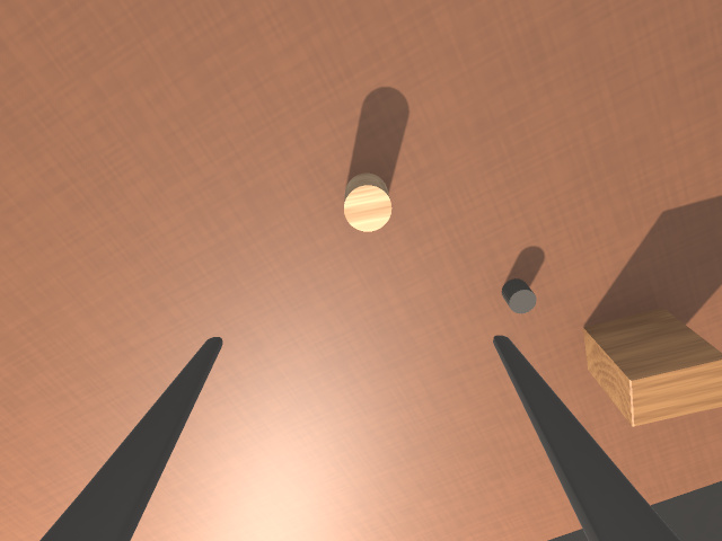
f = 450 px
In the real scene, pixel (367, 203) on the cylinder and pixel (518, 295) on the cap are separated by 11.6 cm, point to point.
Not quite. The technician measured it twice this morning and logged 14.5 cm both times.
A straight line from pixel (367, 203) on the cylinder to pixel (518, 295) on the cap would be 14.5 cm long.
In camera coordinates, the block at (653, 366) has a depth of 32.6 cm.
